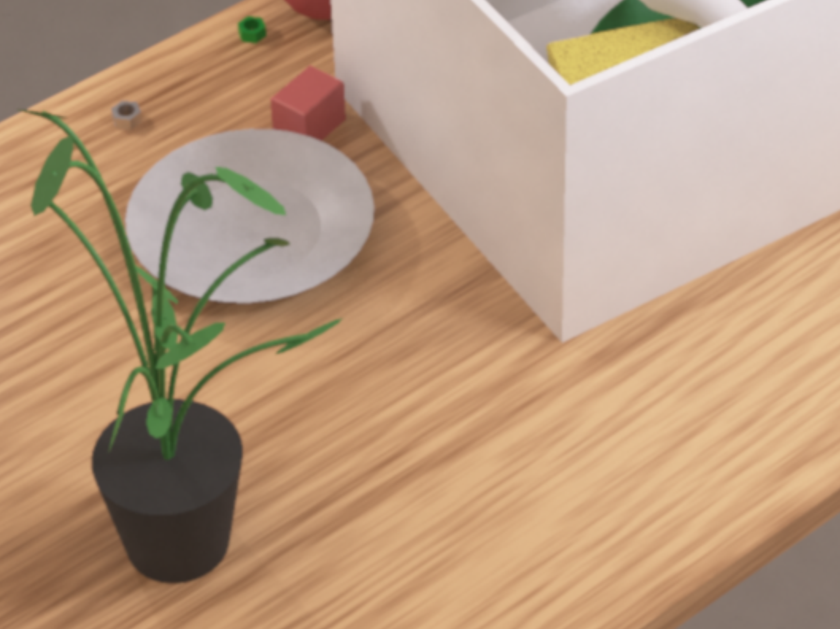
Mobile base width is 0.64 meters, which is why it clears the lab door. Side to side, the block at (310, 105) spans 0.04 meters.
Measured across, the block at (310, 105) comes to 0.04 meters.
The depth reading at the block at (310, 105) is 1.49 meters.
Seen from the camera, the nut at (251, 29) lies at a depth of 1.59 meters.
